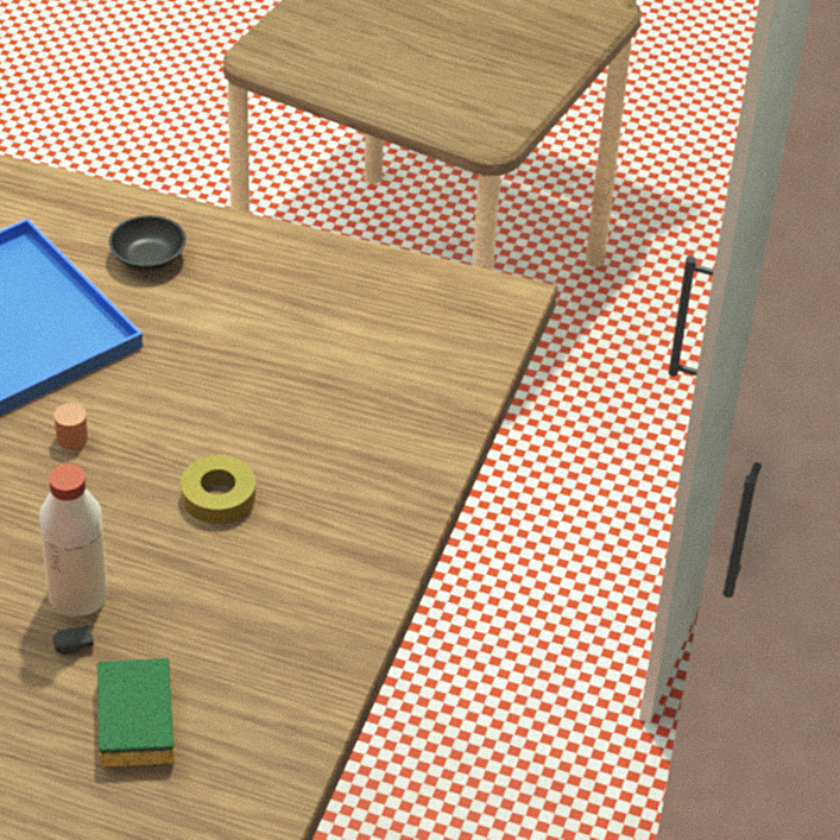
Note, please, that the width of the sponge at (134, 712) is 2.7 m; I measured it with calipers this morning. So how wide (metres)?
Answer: 2.7 m can't be right. It looks like about 0.06 m.
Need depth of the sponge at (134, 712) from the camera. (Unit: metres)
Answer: 1.92 m
